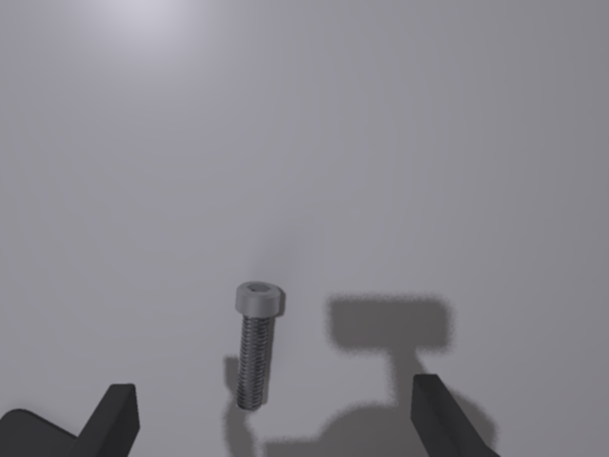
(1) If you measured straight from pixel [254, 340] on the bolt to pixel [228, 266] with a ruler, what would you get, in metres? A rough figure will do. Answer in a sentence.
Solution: Going straight from pixel [254, 340] on the bolt to pixel [228, 266] covers 0.04 m.
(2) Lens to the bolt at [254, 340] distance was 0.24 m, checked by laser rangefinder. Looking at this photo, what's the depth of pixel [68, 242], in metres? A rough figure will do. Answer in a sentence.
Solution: The camera sees pixel [68, 242] at a depth of 0.23 m.
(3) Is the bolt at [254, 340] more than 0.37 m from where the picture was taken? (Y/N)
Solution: N.
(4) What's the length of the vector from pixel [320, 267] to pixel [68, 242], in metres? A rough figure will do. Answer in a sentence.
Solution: Between pixel [320, 267] and pixel [68, 242], the distance is 0.15 m.
